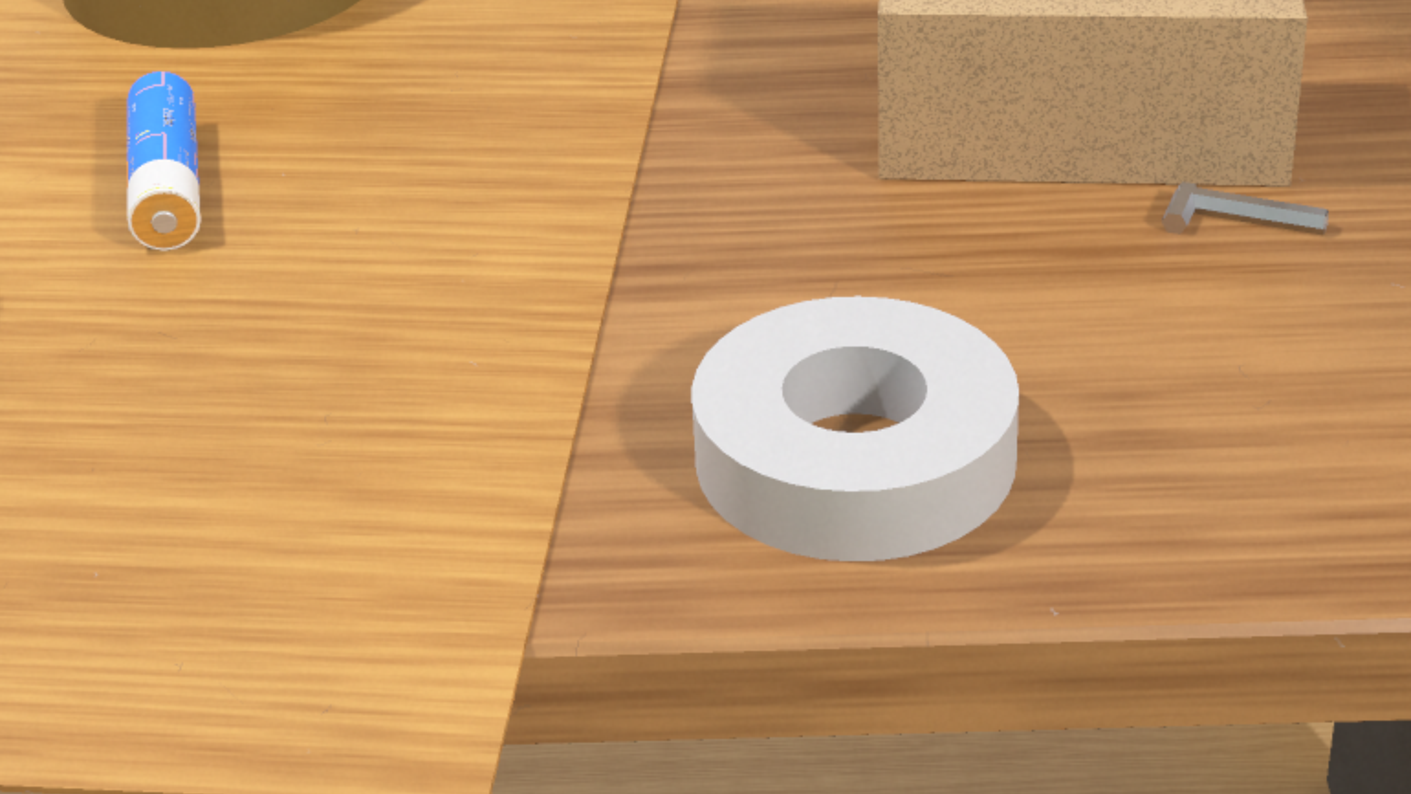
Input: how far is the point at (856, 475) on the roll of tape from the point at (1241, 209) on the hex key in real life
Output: 160 mm
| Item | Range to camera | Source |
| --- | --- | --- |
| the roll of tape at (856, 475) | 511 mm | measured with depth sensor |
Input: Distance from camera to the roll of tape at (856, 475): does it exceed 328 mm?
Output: yes
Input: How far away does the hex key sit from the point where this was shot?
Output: 618 mm
